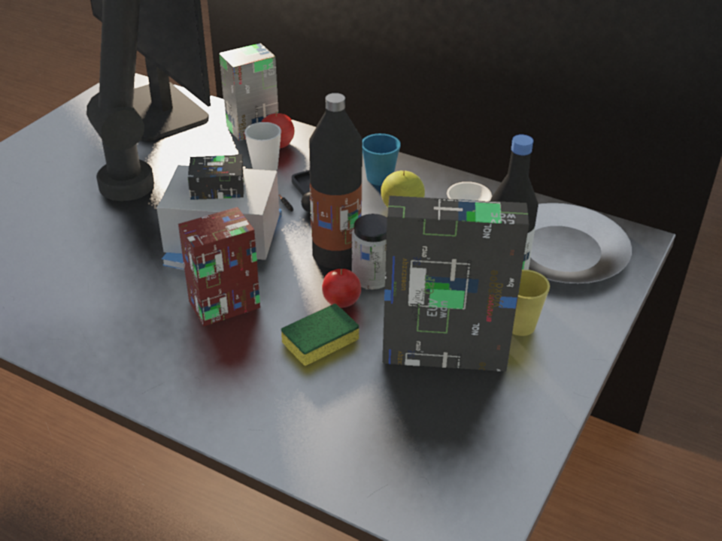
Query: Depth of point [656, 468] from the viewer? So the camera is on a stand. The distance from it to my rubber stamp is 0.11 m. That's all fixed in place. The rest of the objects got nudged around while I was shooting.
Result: 2.44 m
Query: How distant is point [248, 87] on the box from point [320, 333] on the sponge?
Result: 0.67 m
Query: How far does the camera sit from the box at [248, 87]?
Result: 1.89 m
